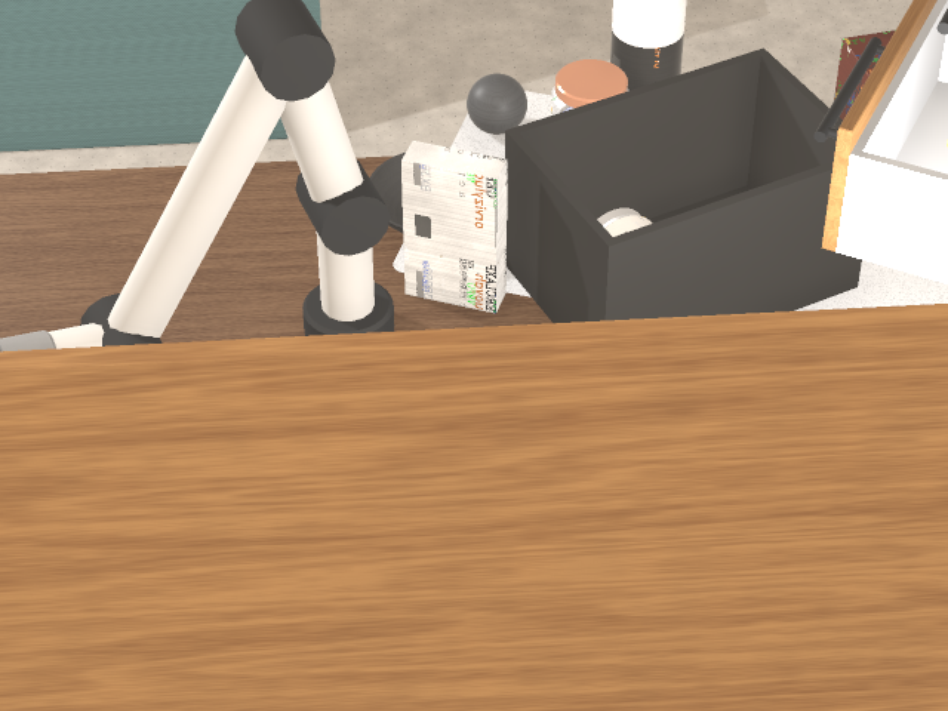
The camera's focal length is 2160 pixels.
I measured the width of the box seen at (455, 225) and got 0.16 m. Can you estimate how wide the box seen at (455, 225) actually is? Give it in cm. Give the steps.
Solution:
Physical size = 16.0 cm (your figure)
So the width is 16.0 cm.
